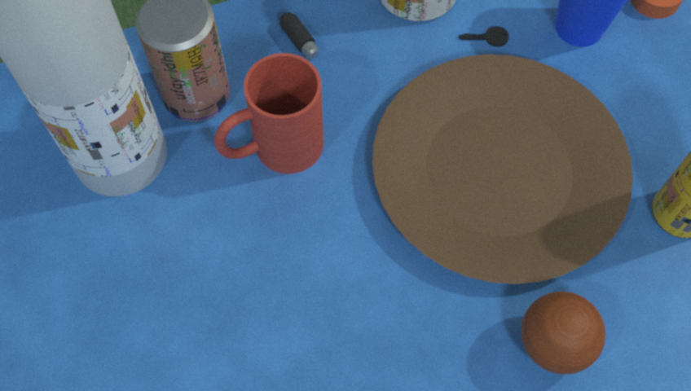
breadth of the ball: 0.065 m
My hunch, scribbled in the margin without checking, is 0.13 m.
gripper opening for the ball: 0.065 m
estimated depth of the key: 0.83 m
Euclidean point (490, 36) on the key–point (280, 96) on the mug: 0.23 m
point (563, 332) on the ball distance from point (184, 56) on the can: 0.382 m
